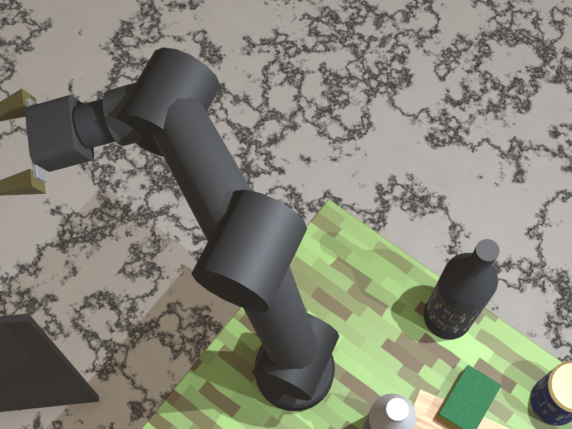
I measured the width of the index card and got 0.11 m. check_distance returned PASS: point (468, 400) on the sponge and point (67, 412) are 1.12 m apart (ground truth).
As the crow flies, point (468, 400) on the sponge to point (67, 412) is 1.12 m.
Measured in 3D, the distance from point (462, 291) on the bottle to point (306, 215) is 1.14 m.
